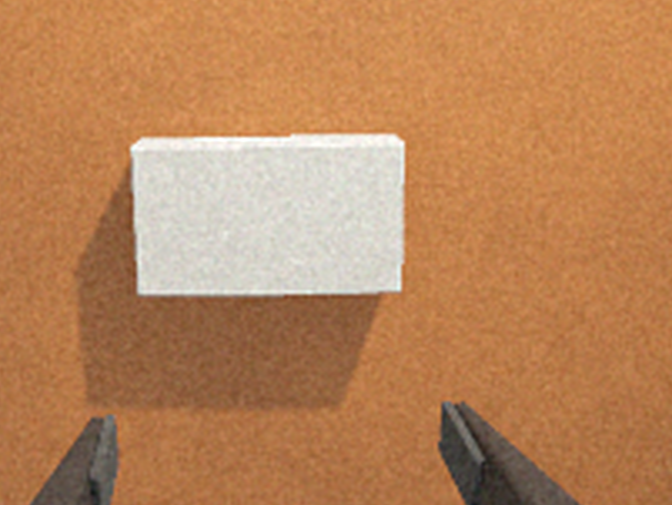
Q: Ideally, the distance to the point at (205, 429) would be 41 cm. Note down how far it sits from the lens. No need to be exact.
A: It's 40 cm away.
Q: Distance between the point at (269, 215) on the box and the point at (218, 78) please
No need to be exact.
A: It comes to 7 cm.
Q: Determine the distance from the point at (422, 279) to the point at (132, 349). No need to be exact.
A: 15 cm or so.
